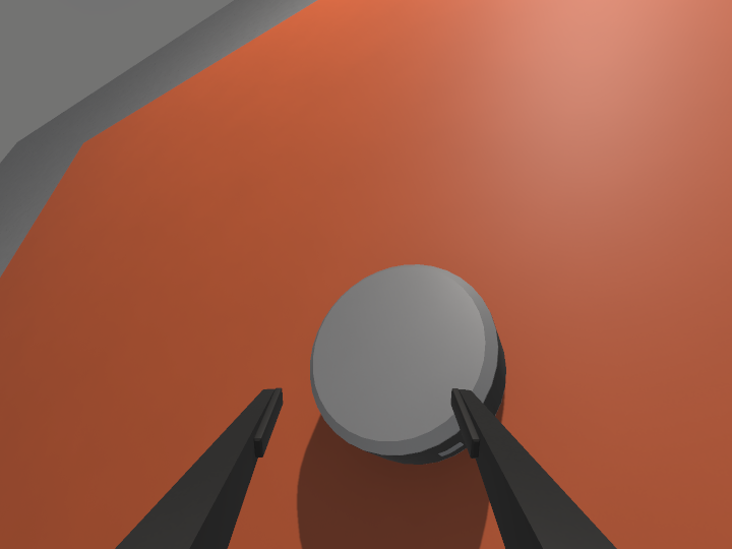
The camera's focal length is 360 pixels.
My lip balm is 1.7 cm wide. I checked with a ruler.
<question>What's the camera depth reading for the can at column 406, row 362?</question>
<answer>Roughly 14.8 cm from the viewpoint.</answer>
